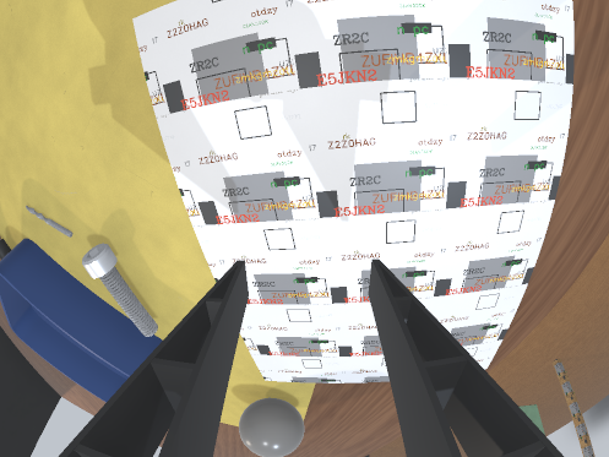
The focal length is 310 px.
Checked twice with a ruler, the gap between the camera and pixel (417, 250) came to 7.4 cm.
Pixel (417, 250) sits 7.4 cm from the camera.
